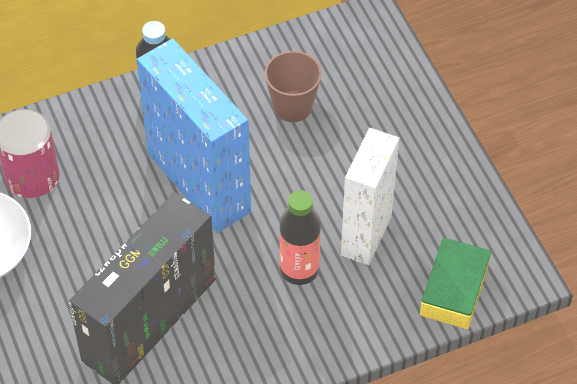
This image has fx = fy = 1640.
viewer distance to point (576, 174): 3.09 m.
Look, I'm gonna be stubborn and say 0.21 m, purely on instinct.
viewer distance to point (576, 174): 3.09 m.
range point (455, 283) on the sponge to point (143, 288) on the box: 0.41 m.
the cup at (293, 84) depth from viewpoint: 2.31 m.
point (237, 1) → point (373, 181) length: 0.68 m.
